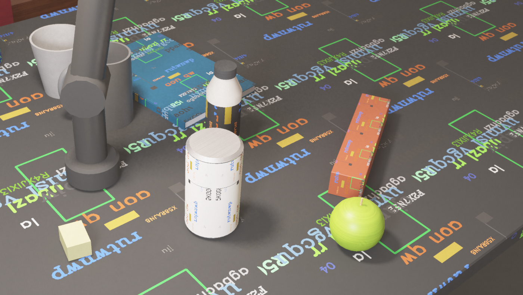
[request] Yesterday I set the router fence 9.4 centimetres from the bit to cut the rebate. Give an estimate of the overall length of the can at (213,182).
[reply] 13.3 centimetres
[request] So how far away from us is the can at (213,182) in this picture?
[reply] 81.5 centimetres
